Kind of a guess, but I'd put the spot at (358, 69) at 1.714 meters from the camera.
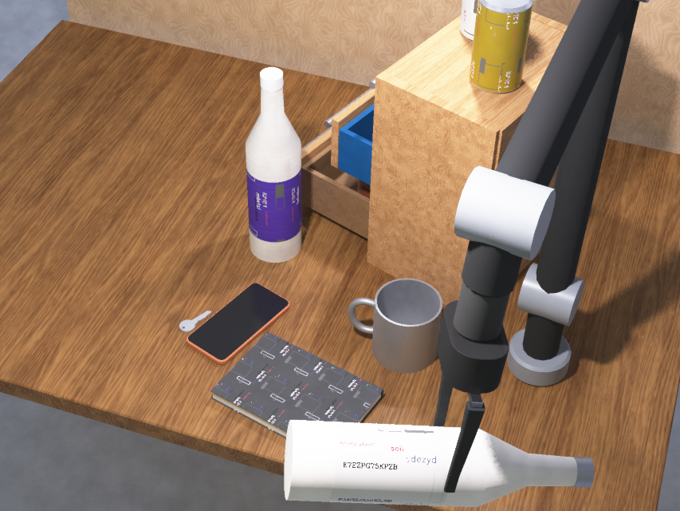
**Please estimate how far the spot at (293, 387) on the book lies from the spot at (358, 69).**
0.75 meters

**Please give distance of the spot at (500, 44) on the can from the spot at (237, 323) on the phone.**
0.516 meters

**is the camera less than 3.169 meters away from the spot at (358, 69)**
yes

